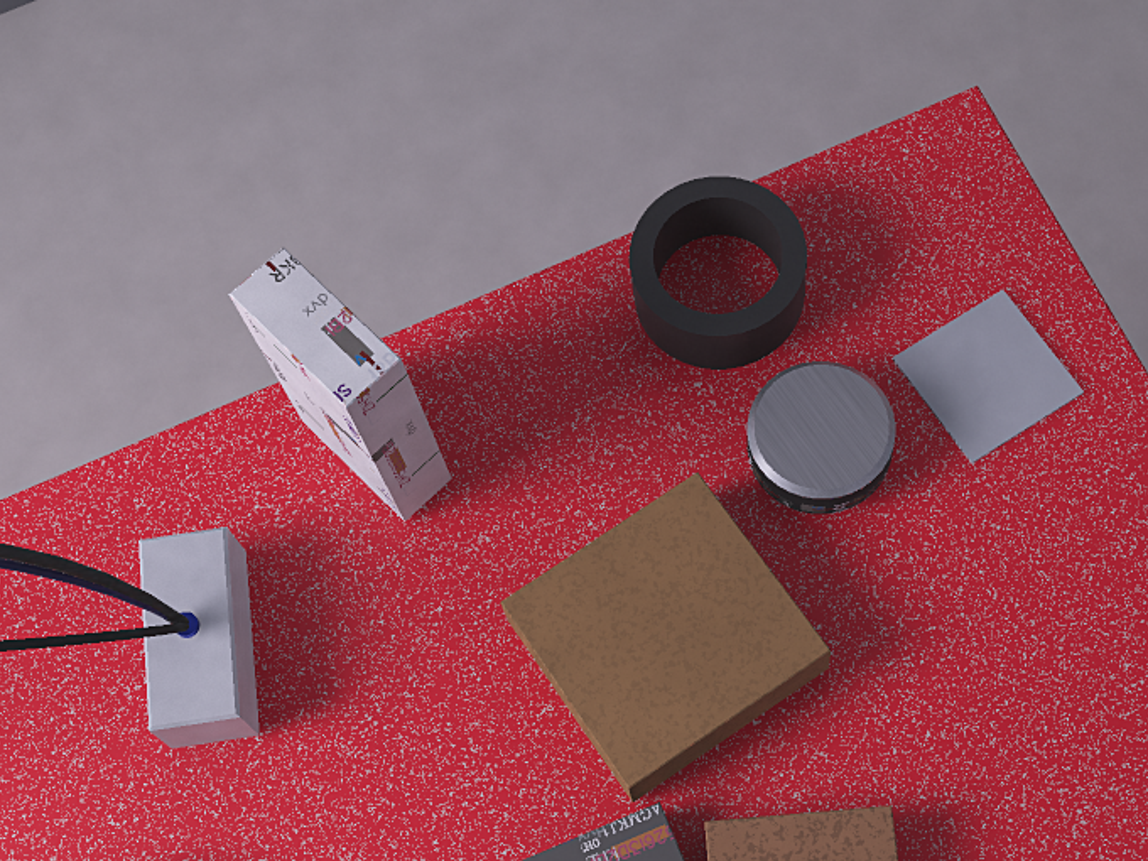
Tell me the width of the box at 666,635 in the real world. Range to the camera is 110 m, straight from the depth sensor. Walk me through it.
110 m can't be right, so I'll go by the picture.
Depth ≈ 106.5 cm
Endpoints: (564, 703), (765, 566)
Span in the image = √((765 - 564)² + (703 - 566)²) = 243 px
Focal length ≈ 1940 px
Real span = depth × span in the image / focal length = 106.5 × 243 / 1940 = 13.3 cm
